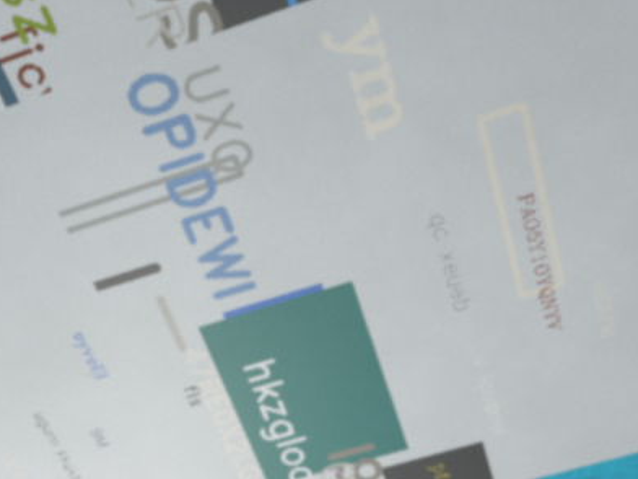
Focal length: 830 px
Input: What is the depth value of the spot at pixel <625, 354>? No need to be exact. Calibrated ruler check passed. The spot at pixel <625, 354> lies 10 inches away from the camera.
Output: 10 inches
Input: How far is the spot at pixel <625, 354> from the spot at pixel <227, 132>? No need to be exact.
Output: 5 inches
